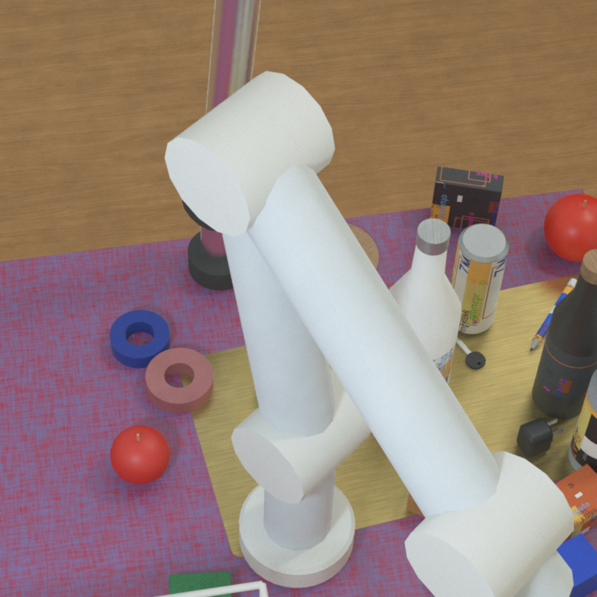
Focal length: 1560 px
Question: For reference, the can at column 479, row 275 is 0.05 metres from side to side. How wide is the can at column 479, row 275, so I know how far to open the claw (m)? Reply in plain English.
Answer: 0.05 metres, as you mentioned.

